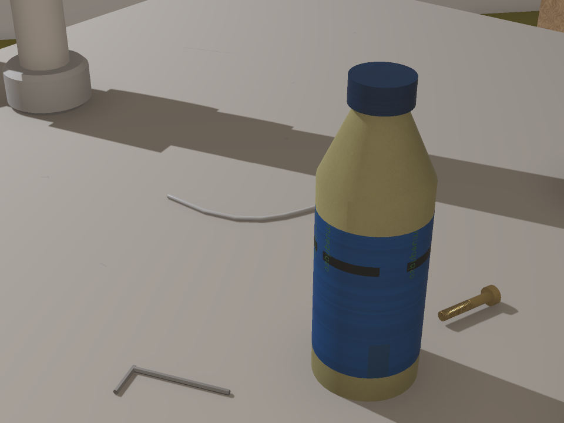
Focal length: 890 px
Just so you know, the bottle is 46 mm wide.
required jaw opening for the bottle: 46 mm
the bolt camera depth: 430 mm
